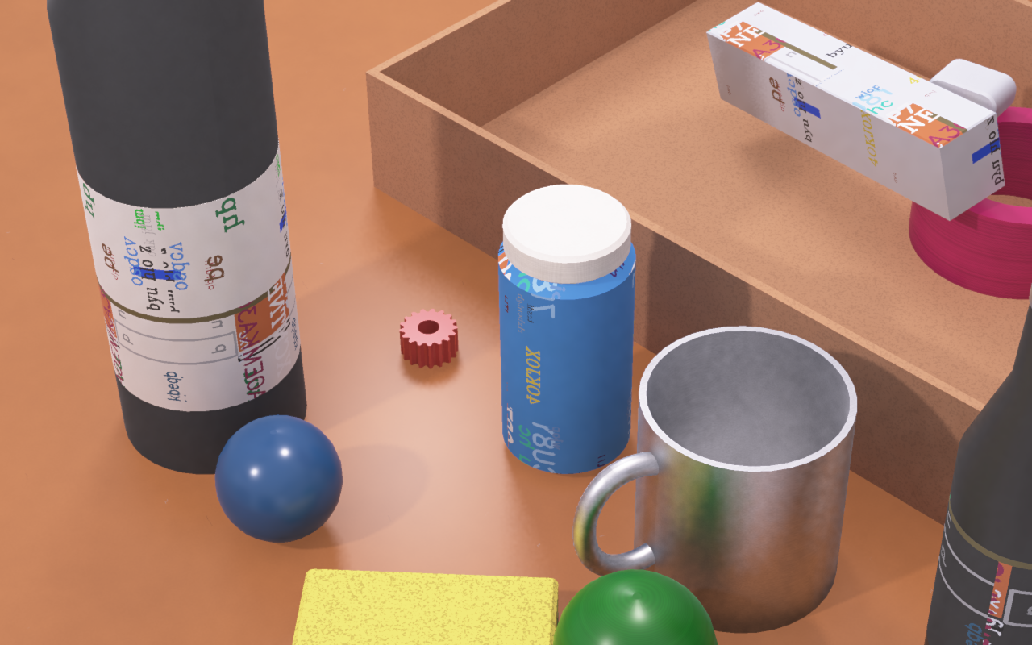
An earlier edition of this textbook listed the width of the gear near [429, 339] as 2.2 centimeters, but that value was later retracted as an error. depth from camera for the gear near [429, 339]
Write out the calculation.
True size ≈ 2.8 cm
Opposite edges: (400, 339), (457, 337)
Size in pixels = sqrt((457 - 400)^2 + (339 - 337)^2) = 57 px
Focal length ≈ 2030 px
Distance = focal length * true size / size in pixels = 2030 * 2.8 / 57 = 99.7 cm
